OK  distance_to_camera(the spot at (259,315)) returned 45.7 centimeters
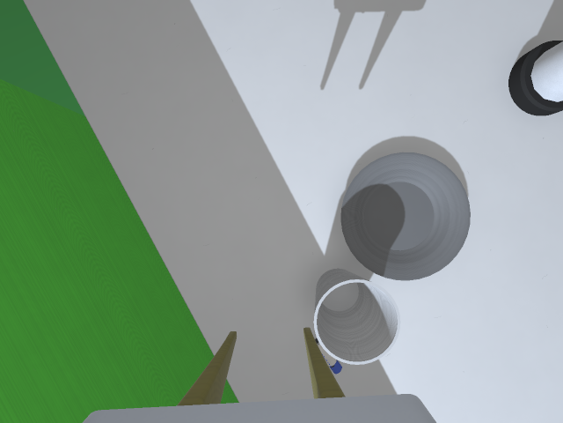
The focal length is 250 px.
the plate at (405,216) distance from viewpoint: 44.1 centimeters
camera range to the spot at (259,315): 45.7 centimeters
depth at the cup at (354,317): 41.8 centimeters
